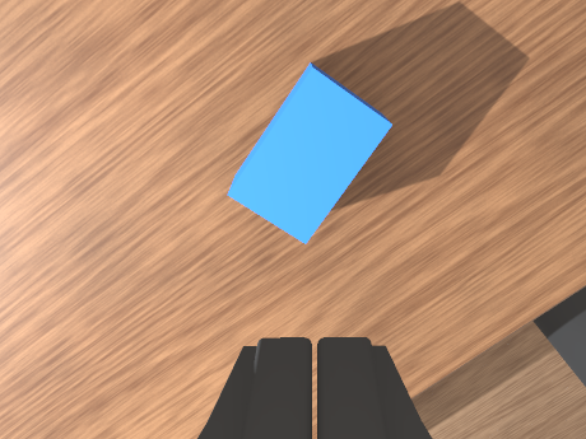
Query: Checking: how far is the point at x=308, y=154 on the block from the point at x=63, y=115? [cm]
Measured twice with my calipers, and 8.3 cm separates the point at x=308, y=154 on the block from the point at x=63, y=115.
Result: 8.3
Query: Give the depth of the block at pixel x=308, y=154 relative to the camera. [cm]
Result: 17.3
